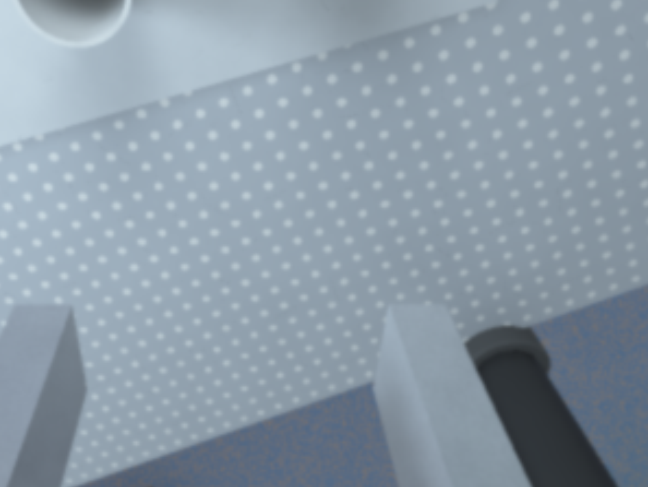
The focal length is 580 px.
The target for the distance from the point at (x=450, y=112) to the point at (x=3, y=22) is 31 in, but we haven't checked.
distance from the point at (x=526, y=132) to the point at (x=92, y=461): 22 in.
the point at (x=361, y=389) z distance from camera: 77 in.
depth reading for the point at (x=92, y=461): 26 in.
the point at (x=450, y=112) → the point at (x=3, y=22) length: 14 in.
